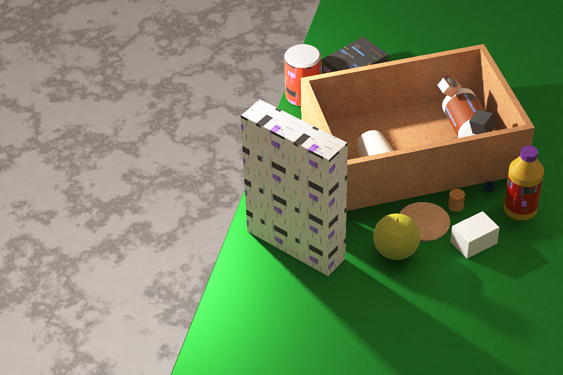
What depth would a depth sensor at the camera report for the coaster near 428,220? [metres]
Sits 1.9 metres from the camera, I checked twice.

1.9 metres.

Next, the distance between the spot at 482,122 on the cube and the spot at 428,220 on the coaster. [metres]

Approx. 0.17 metres.

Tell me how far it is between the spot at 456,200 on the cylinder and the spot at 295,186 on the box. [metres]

Approx. 0.29 metres.

